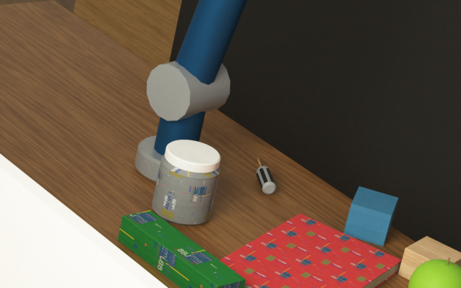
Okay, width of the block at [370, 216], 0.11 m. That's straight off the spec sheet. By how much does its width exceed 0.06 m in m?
0.05 m
